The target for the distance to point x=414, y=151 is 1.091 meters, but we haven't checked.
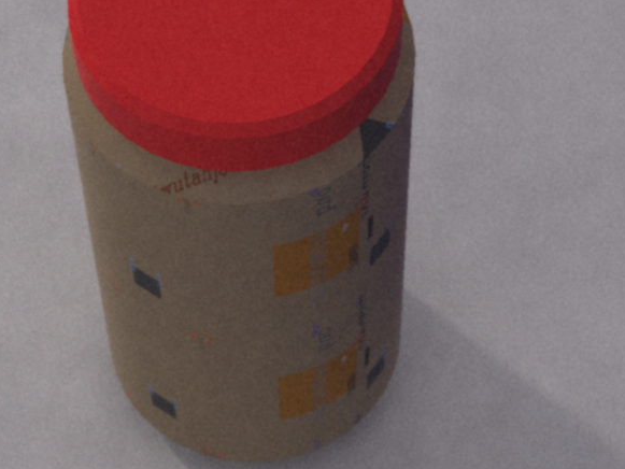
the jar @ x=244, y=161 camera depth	0.424 meters.
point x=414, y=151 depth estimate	0.575 meters.
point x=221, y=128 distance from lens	0.417 meters.
